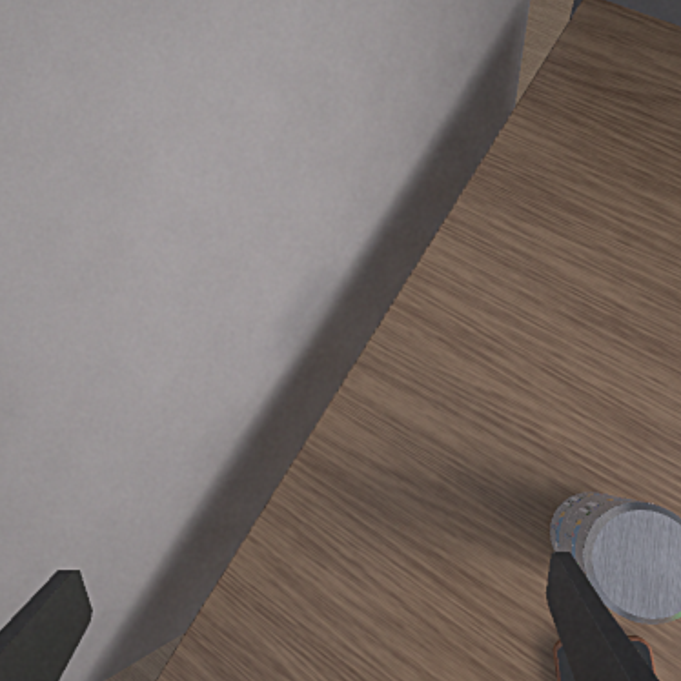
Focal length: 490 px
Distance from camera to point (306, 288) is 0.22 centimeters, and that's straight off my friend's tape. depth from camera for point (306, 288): It looks closer to 45 centimeters, so I'd double-check that 0.22 centimeters.
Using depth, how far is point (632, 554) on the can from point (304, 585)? 26.6 centimeters
